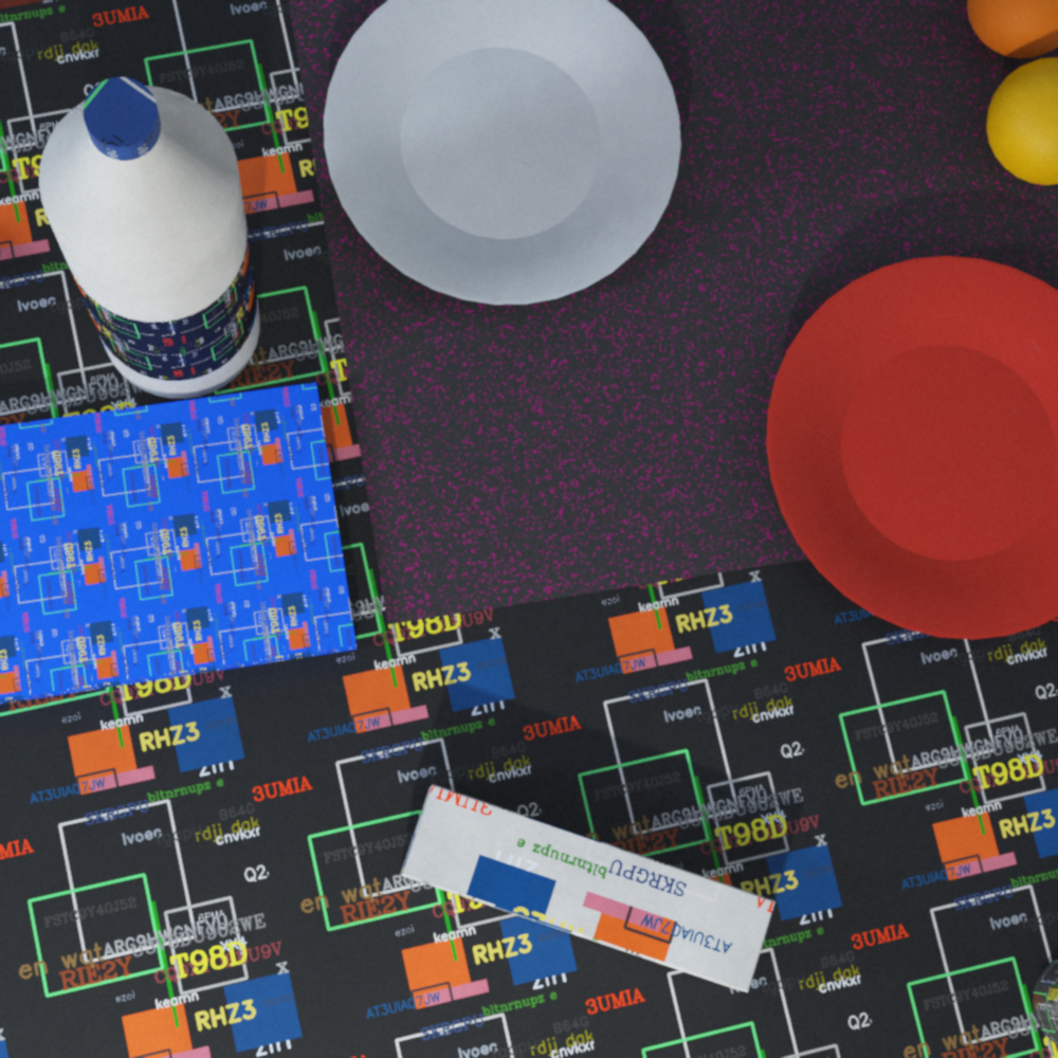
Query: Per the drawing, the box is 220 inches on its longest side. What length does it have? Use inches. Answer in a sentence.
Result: It looks closer to 7.5 inches, so I'd double-check that 220 inches.
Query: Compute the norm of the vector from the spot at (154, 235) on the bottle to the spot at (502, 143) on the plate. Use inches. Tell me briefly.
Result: About 13.1 inches apart.
